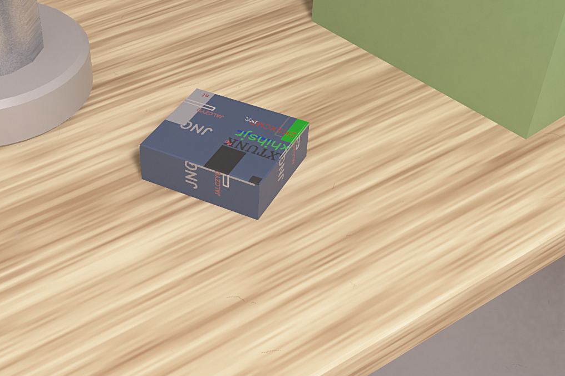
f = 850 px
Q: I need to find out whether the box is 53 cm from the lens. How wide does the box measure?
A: 9 cm
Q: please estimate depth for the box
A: 50 cm
